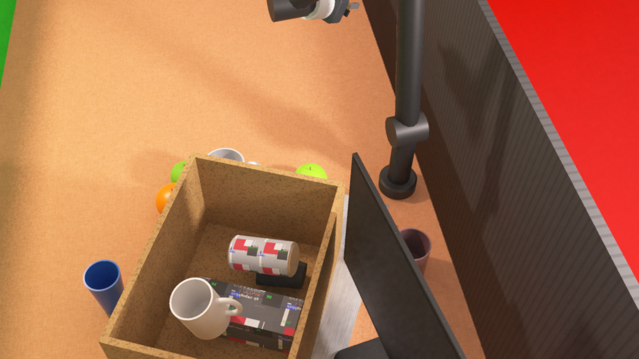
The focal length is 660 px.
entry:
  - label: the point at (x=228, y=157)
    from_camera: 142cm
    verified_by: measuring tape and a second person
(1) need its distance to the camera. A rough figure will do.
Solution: The camera is 142cm from the point at (x=228, y=157).
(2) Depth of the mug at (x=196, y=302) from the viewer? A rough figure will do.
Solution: Depth: 118cm.
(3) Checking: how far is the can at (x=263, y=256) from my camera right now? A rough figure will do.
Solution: 119cm.
